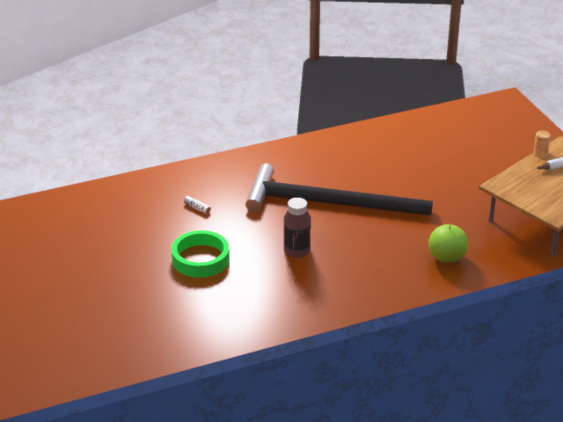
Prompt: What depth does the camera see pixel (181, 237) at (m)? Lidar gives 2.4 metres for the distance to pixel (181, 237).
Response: 2.4 metres

